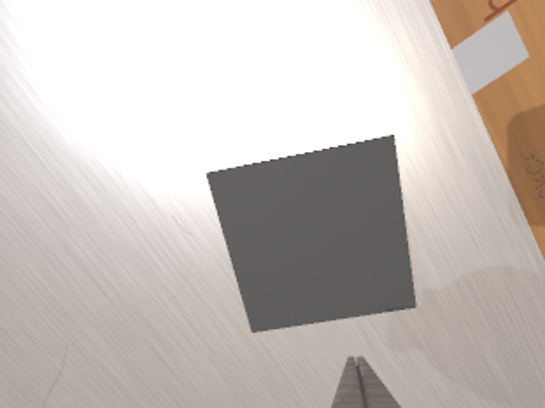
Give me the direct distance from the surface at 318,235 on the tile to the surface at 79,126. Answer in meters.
0.131 m
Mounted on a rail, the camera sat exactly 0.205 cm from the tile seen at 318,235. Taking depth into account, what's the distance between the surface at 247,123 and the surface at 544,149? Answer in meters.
0.144 m
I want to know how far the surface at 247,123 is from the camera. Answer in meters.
0.199 m
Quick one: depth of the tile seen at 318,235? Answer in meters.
It looks closer to 0.205 m, so I'd double-check that 0.205 cm.
